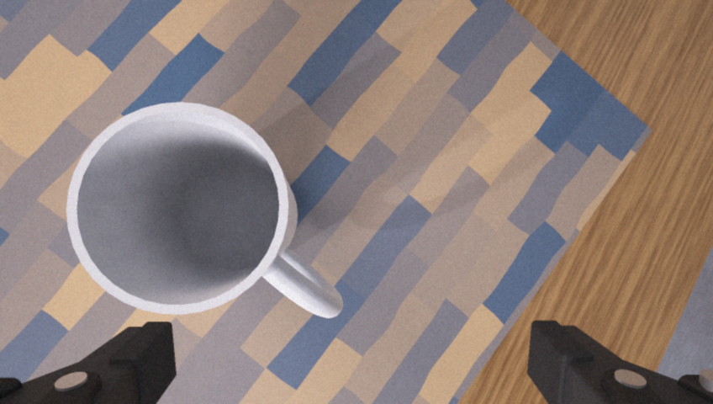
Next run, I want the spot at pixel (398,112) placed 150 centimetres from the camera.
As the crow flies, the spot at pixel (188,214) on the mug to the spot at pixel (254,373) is 10 centimetres.
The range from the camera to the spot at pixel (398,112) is 25.3 centimetres.
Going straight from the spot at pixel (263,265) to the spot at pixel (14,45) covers 22 centimetres.
